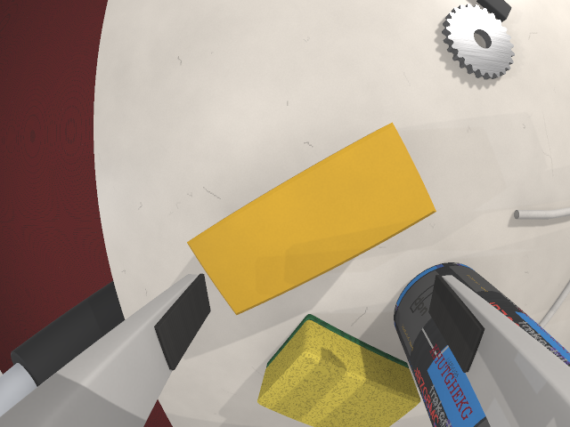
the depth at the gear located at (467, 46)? about 4.5 inches
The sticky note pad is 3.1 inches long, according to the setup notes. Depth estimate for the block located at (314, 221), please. about 4.1 inches
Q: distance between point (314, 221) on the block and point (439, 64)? about 4.8 inches
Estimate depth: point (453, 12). about 4.5 inches
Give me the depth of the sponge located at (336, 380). about 5.1 inches
